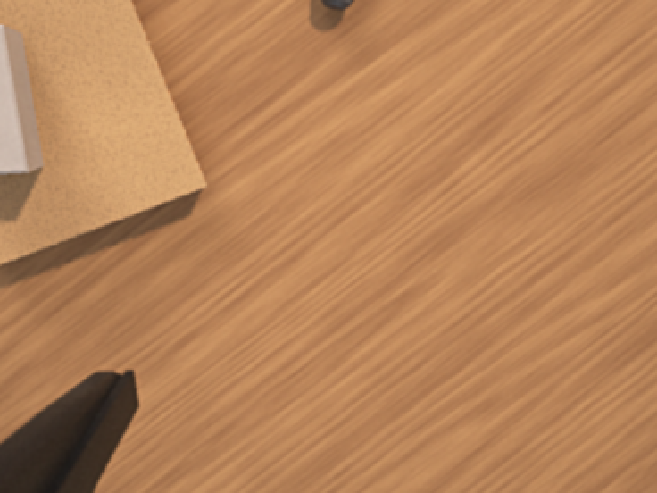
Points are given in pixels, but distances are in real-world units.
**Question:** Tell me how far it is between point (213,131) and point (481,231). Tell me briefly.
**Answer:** The straight-line distance between point (213,131) and point (481,231) is 0.175 m.

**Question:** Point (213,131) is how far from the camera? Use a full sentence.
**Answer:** Relative to the camera, point (213,131) sits at a depth of 0.367 m.

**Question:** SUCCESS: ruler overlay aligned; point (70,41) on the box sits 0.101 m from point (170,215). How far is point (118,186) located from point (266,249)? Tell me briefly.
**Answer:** The distance from point (118,186) to point (266,249) is 0.092 m.

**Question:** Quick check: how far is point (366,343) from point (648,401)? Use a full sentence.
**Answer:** In the real scene, point (366,343) and point (648,401) are separated by 0.223 m, point to point.

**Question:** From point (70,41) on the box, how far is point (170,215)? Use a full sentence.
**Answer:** The 3D distance between point (70,41) on the box and point (170,215) comes to 0.101 m.

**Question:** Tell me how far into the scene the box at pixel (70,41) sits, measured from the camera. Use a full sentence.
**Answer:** The distance between the lens and the box at pixel (70,41) is 0.321 m.

